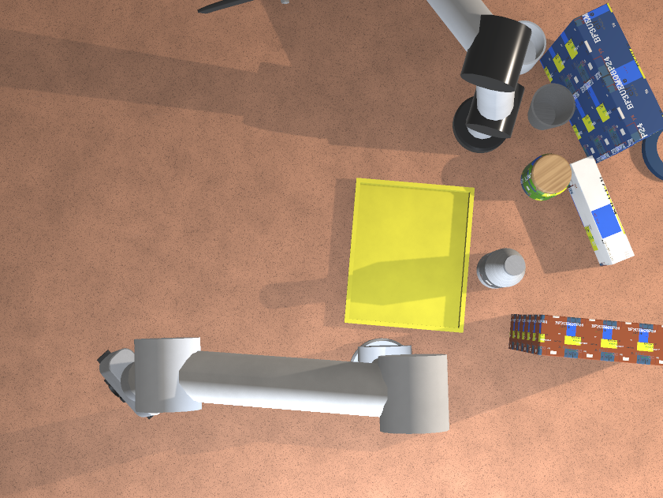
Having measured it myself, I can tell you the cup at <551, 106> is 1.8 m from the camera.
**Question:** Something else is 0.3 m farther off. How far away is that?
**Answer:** 2.1 m

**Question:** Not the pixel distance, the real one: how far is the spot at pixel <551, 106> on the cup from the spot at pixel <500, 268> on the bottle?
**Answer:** 0.3 m

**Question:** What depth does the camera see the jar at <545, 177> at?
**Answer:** 1.7 m

